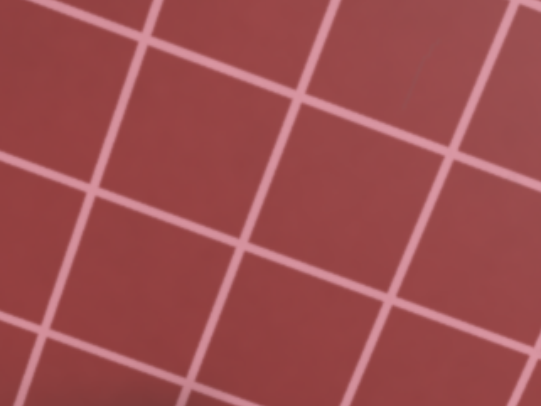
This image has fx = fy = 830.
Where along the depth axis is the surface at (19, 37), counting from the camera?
12 cm
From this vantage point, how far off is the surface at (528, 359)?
13 cm
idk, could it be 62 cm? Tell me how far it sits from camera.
13 cm
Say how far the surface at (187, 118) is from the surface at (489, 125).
4 cm
